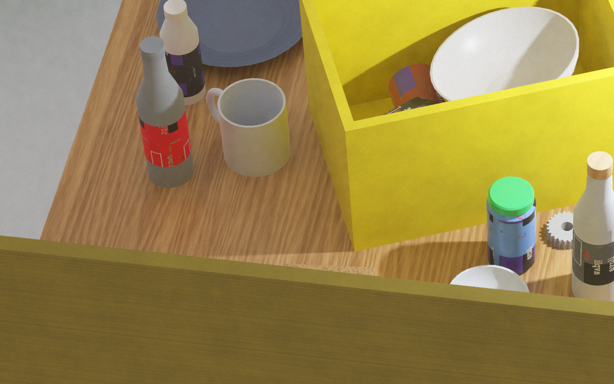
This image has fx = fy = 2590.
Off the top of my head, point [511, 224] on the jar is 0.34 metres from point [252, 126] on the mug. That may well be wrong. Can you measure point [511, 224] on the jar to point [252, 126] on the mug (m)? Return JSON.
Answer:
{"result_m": 0.37}
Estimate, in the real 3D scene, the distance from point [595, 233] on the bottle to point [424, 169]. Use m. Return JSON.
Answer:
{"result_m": 0.24}
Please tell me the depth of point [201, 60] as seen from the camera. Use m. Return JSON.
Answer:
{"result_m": 3.42}
